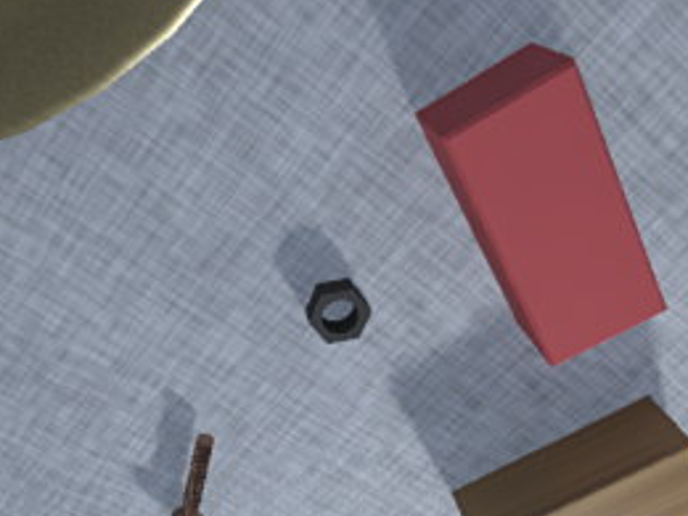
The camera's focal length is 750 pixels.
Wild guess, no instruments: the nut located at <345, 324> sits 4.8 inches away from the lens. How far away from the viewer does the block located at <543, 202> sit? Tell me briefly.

It's 7.6 inches away.

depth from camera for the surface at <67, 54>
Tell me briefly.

Approximately 6.5 inches.

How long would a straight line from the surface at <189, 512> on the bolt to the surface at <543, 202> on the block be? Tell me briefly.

Around 5.6 inches, point to point.

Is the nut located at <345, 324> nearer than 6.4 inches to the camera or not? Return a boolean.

False

